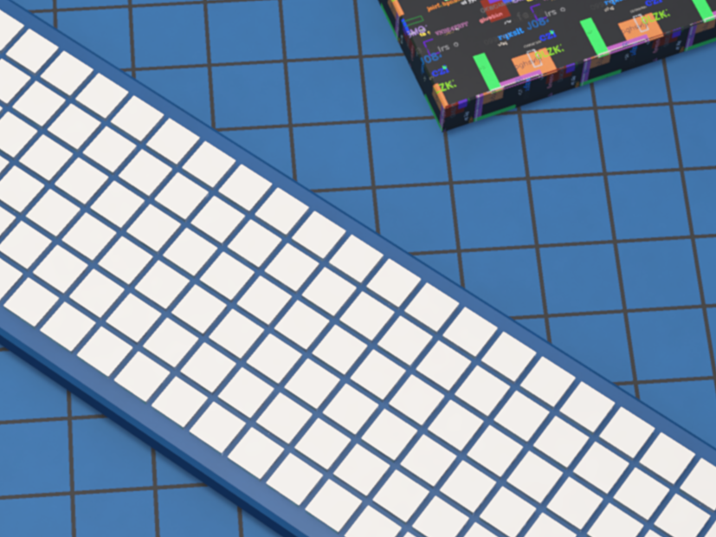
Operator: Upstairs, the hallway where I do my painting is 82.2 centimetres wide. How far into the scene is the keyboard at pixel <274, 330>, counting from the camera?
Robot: Its depth is about 110.5 centimetres.
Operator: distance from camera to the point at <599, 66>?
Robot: About 117.3 centimetres.
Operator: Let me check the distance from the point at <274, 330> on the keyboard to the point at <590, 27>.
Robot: Straight line: 19.8 centimetres.
